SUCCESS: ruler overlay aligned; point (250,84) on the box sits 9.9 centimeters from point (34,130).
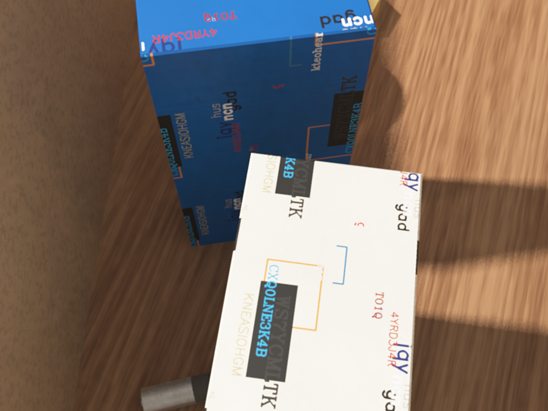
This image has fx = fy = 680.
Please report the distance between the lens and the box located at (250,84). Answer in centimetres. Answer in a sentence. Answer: It's 27.3 centimeters away.
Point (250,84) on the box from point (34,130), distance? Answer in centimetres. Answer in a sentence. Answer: It comes to 9.9 centimeters.
